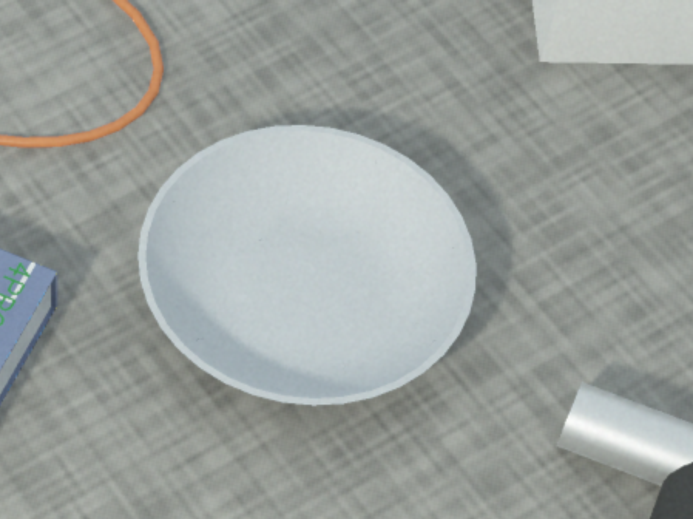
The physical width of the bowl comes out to 13 centimetres.
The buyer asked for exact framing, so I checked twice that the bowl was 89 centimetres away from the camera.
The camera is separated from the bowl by 89 centimetres.
